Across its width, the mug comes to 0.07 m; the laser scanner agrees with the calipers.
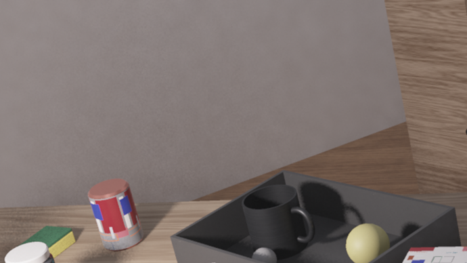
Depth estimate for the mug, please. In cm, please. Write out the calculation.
Physical size ≈ 7.0 cm (from the question)
Endpoints: (249, 229), (308, 214)
Size in the image = sqrt((308 - 249)^2 + (229 - 214)^2) = 61 px
Focal length ≈ 1270 px
Depth = focal length * physical size / size in the image = 1270 * 7.0 / 61 = 145.7 cm
